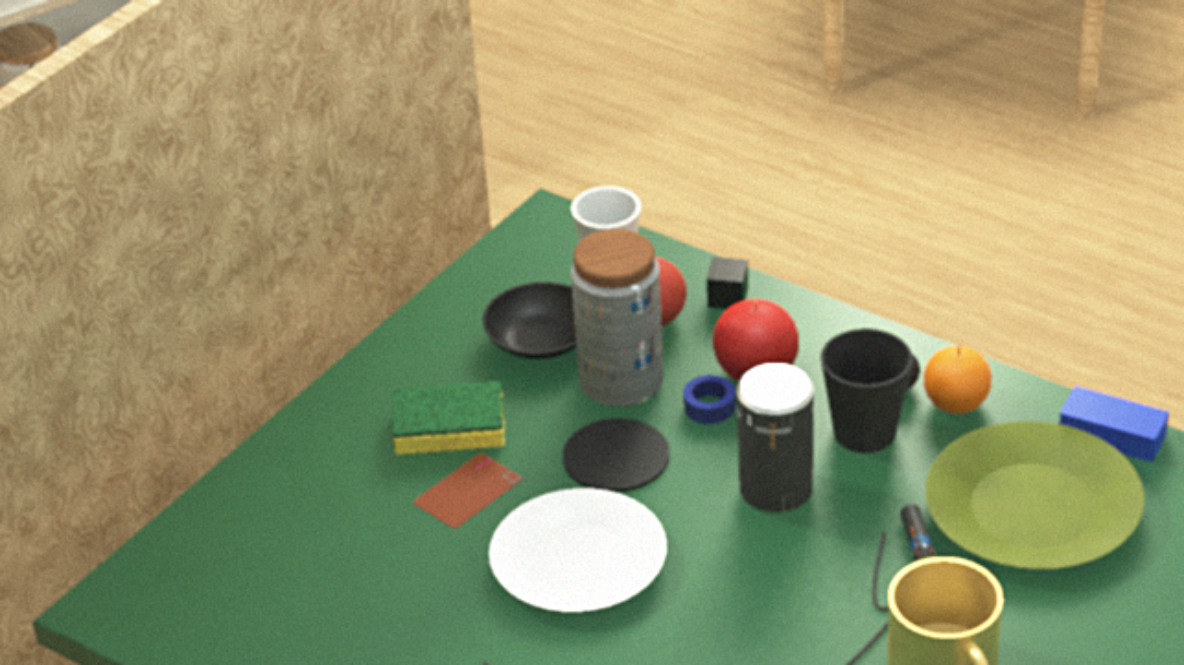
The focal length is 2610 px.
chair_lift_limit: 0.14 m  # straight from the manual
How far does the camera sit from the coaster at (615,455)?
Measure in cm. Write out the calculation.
True span ≈ 9.6 cm
Edge pixels: (562, 455), (669, 455)
Apparent span = 669 - 562 = 107 px
Distance = focal length * true span / apparent span = 2610 * 9.6 / 107 = 234.2 cm
